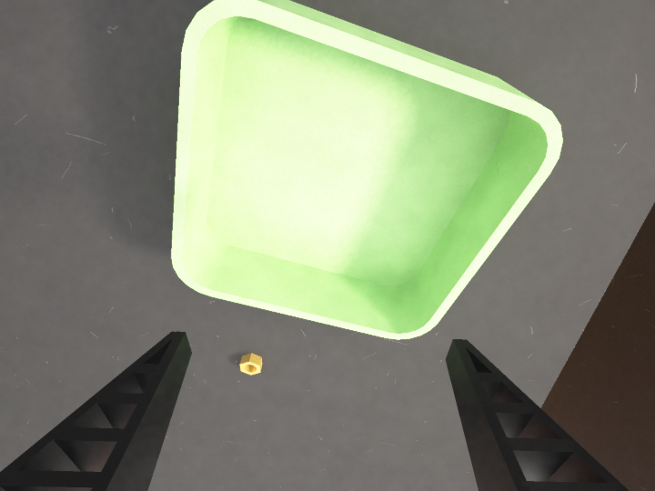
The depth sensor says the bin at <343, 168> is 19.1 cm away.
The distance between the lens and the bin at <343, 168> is 19.1 cm.
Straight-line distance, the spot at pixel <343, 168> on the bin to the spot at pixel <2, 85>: 17.4 cm.
